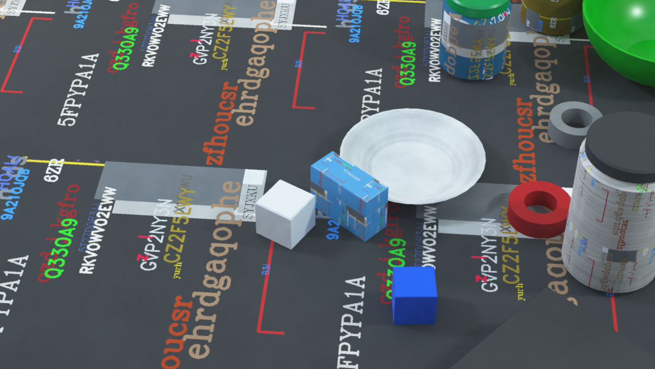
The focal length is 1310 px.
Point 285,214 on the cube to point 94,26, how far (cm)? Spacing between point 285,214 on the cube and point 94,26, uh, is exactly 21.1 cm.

21.1 cm.

